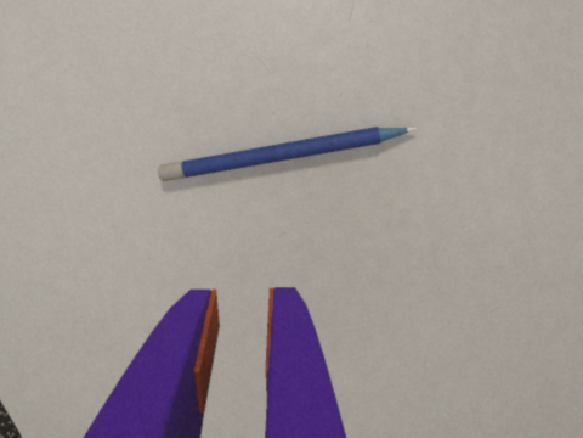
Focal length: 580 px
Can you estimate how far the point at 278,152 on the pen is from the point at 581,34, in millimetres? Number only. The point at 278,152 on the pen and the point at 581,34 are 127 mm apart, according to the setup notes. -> 127
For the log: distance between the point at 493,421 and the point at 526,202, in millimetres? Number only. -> 128
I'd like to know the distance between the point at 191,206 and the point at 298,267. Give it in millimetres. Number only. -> 57
